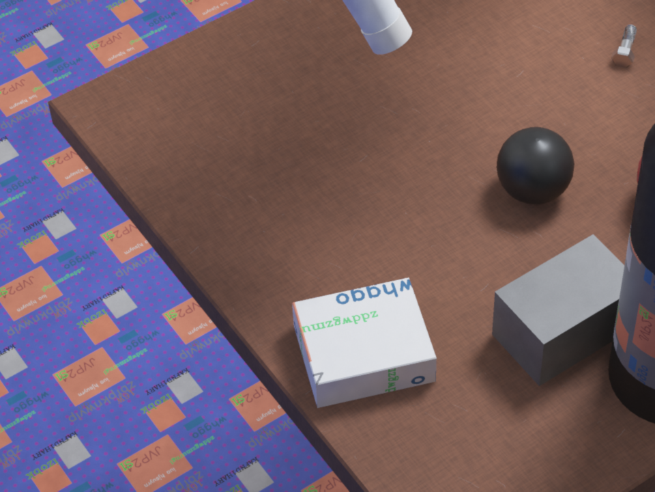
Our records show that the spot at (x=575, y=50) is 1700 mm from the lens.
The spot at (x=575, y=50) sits 1700 mm from the camera.
